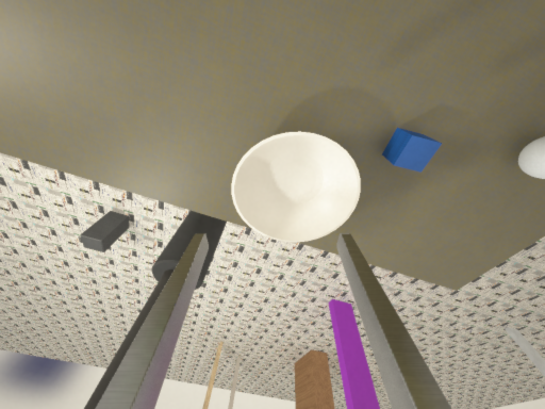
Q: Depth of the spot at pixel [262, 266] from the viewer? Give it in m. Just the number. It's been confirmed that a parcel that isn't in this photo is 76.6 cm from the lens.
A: 1.44
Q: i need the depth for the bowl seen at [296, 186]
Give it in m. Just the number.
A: 0.246
